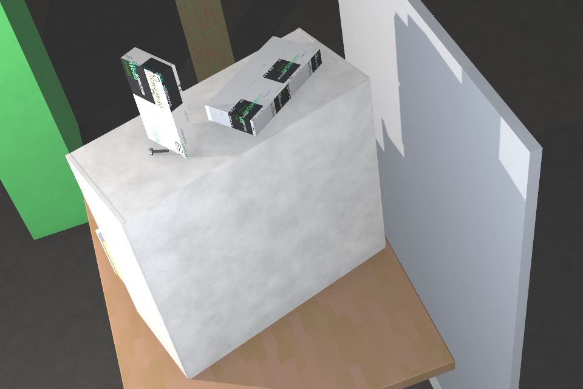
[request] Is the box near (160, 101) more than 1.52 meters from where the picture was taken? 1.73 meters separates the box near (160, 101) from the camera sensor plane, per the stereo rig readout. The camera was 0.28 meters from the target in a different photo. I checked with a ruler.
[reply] Yes.
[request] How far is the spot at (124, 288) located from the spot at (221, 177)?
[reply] It comes to 0.72 meters.
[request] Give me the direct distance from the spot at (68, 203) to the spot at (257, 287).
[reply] Straight line: 2.05 meters.
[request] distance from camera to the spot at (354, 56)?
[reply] Depth: 2.67 meters.
